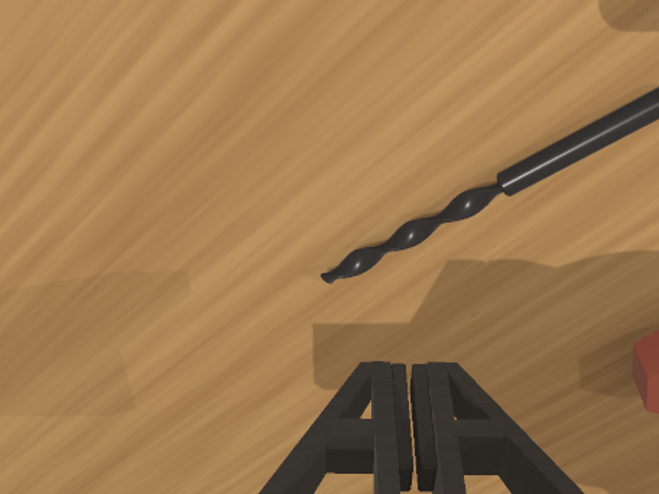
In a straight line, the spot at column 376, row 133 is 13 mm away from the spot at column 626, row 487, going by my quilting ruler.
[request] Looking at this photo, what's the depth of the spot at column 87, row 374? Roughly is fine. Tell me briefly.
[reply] That's 18 cm.
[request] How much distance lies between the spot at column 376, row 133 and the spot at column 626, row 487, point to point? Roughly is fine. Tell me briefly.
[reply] That 13 mm doesn't fit this picture. I'd estimate 13 cm.
